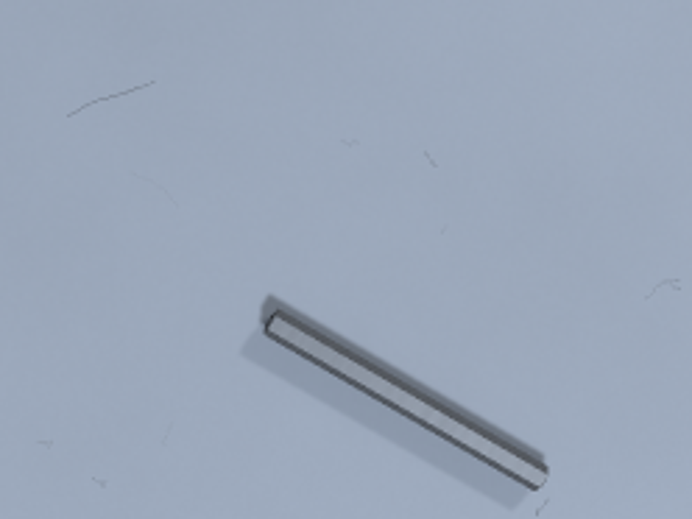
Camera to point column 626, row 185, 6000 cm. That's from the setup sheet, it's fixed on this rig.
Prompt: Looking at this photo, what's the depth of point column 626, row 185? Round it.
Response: That 6000 cm doesn't fit this picture. I'd estimate 20 cm.

